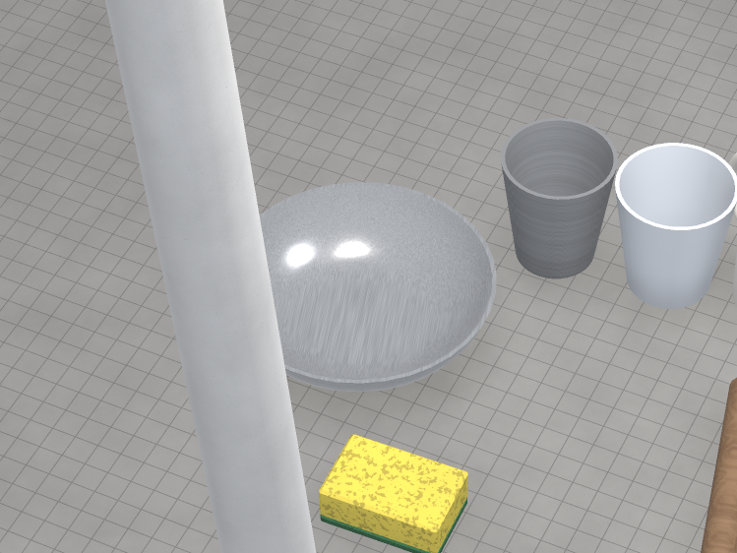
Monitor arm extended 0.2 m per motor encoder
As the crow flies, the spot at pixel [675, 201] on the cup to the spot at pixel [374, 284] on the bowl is 0.23 m.
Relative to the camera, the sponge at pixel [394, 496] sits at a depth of 1.81 m.
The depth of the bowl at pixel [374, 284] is 1.98 m.
